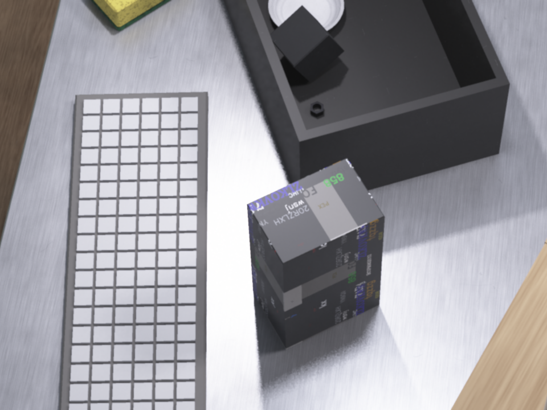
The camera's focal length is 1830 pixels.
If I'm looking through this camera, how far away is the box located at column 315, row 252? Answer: 153 cm
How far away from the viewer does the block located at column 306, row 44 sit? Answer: 176 cm
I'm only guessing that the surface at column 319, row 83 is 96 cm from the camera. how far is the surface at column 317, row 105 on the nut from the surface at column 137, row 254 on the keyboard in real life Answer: 24 cm
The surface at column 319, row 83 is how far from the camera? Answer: 181 cm
